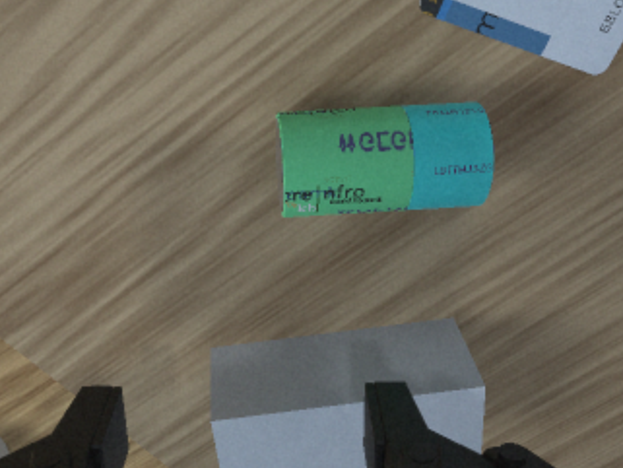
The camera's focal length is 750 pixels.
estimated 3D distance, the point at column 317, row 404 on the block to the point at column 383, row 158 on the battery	7.2 centimetres.
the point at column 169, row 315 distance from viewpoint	22 centimetres.
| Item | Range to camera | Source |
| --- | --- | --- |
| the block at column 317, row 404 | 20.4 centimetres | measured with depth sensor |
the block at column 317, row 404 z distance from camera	20.4 centimetres.
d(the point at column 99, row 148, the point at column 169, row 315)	5.6 centimetres.
